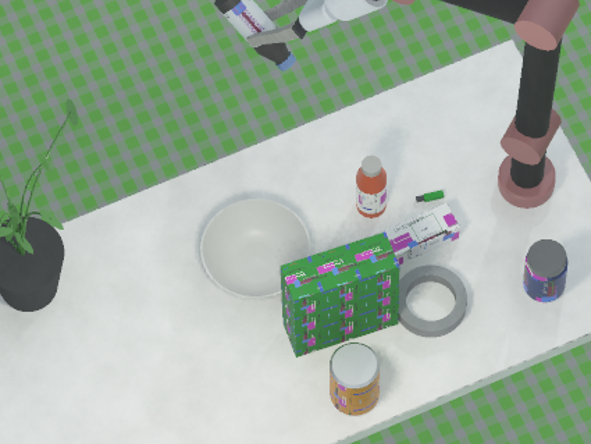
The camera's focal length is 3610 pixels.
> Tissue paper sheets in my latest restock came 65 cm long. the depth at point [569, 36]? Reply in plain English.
Seen from the camera, point [569, 36] lies at a depth of 652 cm.
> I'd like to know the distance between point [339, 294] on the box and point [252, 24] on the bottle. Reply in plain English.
In the real scene, point [339, 294] on the box and point [252, 24] on the bottle are separated by 49 cm, point to point.
